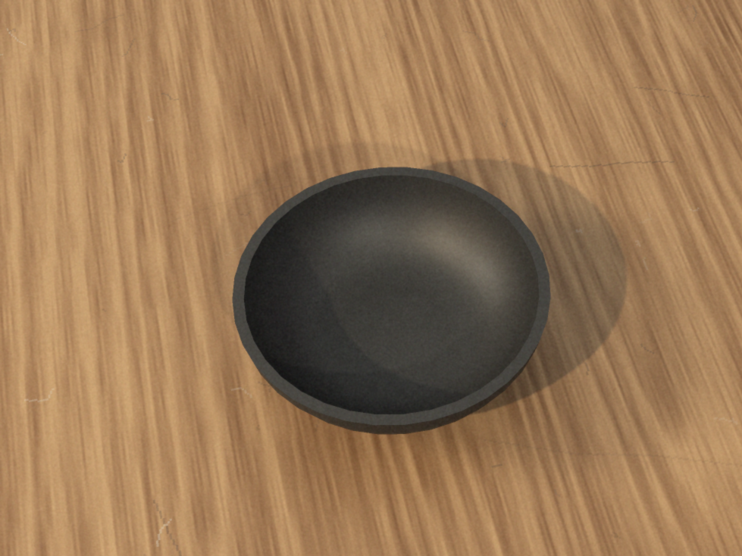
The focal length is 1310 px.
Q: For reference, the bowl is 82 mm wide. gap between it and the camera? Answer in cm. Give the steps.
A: Physical size ≈ 8.2 cm (your figure)
Endpoints: (233, 304), (550, 296)
Apparent size = √((550 − 233)² + (304 − 296)²) = 317 px
Distance from the camera = focal length × physical size / apparent size = 1310 × 8.2 / 317 = 33.9 cm
